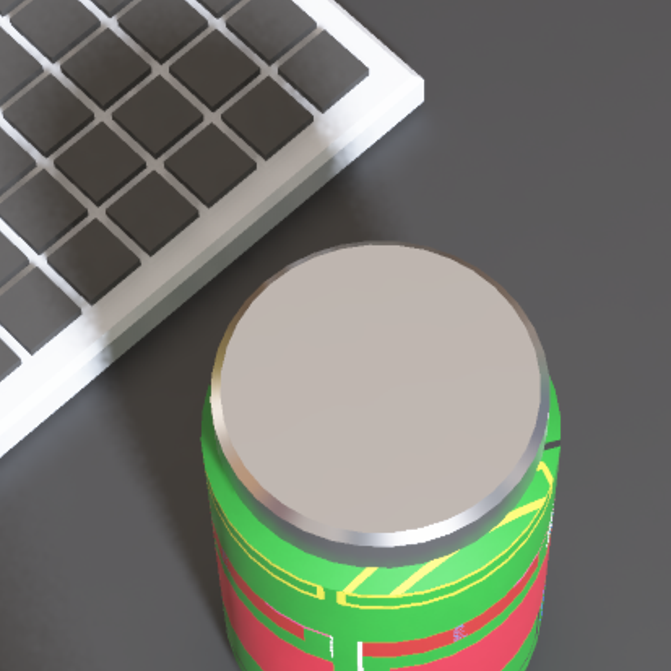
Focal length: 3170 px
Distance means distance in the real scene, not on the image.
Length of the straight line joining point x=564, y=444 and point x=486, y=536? 126mm
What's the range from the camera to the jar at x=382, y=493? 619mm
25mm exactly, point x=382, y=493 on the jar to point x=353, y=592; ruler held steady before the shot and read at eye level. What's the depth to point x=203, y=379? 786mm
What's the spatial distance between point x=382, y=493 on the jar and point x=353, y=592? 25mm
